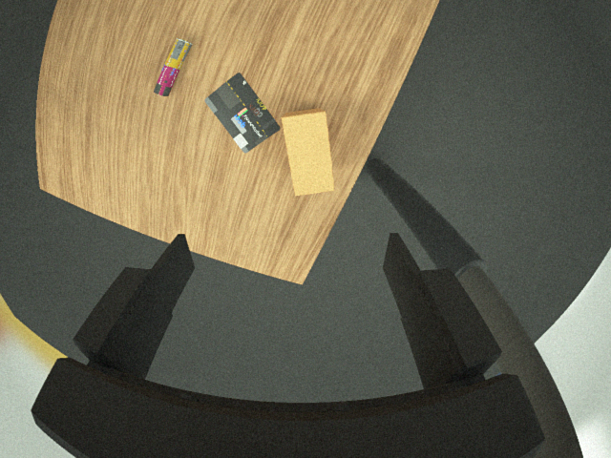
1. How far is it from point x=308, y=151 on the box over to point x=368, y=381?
~250.3 centimetres.
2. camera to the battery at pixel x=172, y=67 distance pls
~20 centimetres.
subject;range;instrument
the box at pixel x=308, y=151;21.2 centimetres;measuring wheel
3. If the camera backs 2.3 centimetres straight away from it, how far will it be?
23.5 centimetres.
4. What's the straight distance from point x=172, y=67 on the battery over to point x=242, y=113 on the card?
~10.3 centimetres.
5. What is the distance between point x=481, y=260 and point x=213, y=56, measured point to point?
~52 centimetres.
